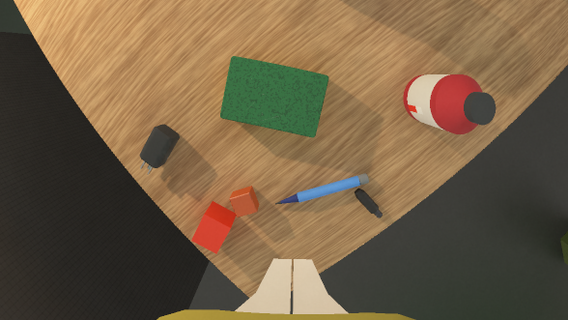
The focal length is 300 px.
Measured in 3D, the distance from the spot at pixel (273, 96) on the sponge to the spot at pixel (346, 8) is 0.147 m.
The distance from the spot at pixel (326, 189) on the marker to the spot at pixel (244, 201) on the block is 0.106 m.
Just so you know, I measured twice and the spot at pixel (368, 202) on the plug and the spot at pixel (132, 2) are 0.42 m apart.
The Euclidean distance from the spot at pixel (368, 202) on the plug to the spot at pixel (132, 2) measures 0.42 m.
